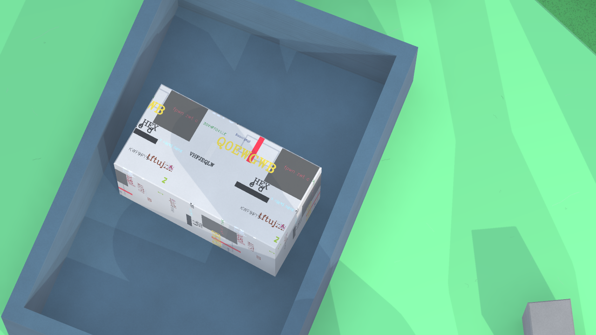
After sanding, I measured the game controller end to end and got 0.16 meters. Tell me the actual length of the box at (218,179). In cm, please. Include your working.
Distance ≈ 185.4 cm
Edge pixels: (131, 133), (304, 225)
Apparent span = √((304 - 131)² + (225 - 133)²) = 196 px
Focal length ≈ 2550 px
True span = distance · apparent span / focal length = 185.4 · 196 / 2550 = 14.3 cm
